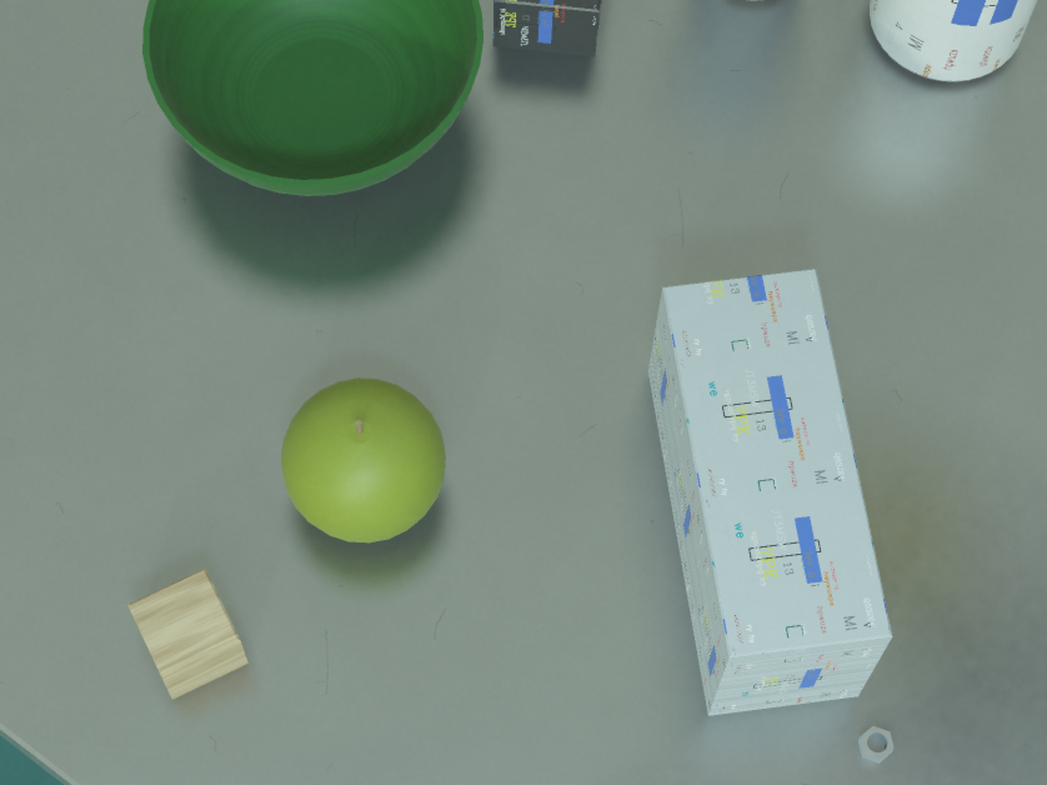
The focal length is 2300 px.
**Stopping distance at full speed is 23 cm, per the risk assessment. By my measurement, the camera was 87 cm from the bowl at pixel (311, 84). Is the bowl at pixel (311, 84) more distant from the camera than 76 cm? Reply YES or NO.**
YES

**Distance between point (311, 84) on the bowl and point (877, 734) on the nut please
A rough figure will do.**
32 cm

